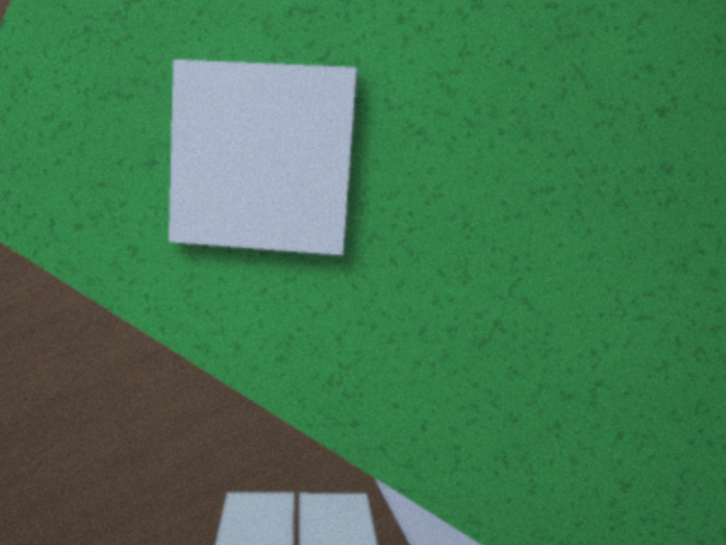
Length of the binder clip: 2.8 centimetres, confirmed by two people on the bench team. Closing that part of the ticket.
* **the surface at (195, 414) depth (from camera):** 117.8 centimetres
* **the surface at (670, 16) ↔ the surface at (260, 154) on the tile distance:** 11.7 centimetres
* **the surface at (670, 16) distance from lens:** 18.2 centimetres
